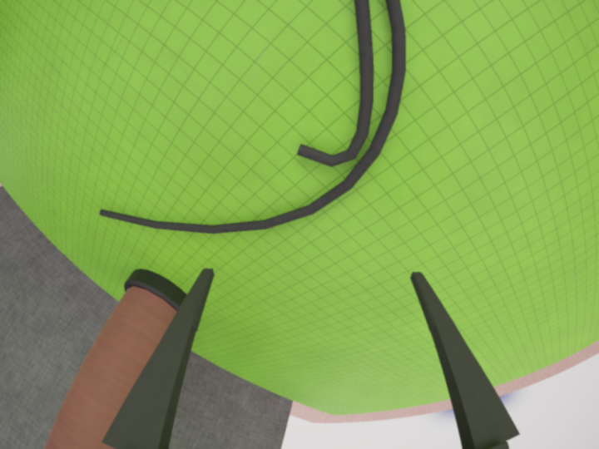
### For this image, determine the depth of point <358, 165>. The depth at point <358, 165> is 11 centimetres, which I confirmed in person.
11 centimetres.

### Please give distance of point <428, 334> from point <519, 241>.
~10.7 centimetres.

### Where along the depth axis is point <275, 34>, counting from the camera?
~8.6 centimetres.

